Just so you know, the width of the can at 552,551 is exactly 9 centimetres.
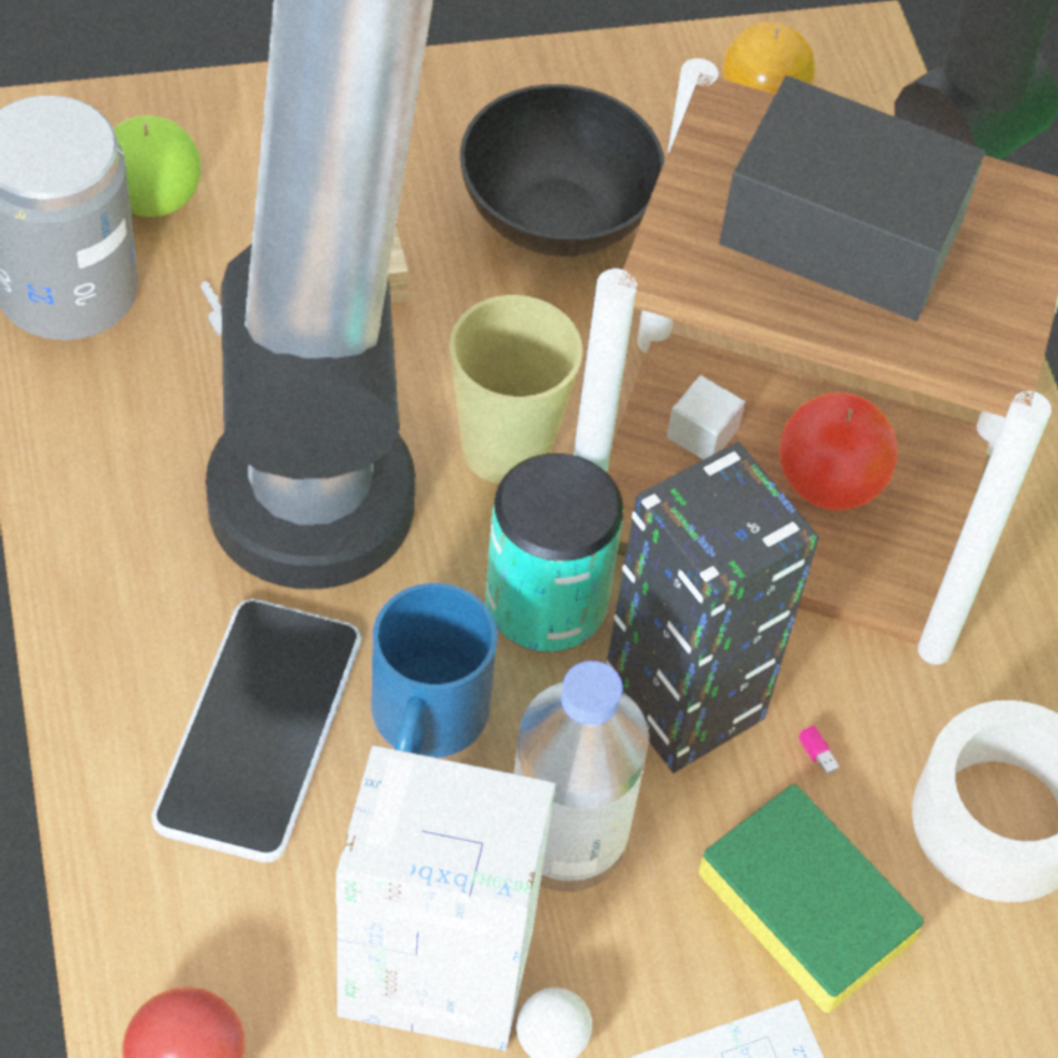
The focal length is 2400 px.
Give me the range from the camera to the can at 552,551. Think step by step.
True size = 9.0 cm (your figure)
Edges: (491, 543), (615, 561)
Size in pixels = sqrt((615 - 491)**2 + (561 - 543)**2) = 125 px
Depth = focal length * true size / size in pixels = 2400 * 9.0 / 125 = 172.8 cm
